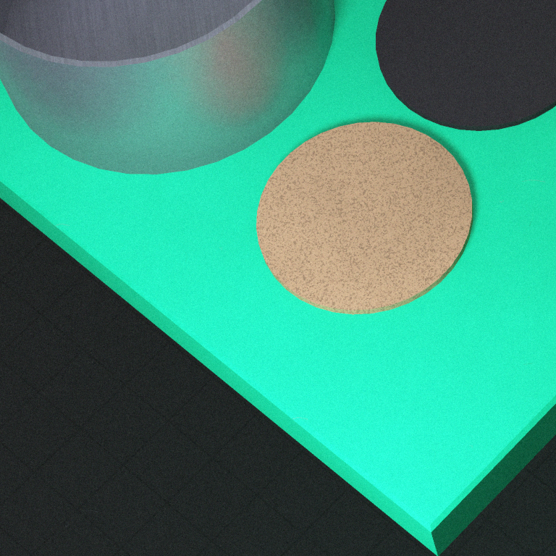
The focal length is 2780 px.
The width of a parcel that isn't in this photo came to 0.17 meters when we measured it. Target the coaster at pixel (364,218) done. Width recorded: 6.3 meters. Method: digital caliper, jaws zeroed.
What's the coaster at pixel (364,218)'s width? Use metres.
6.3 meters can't be right. It looks like about 0.1 meters.

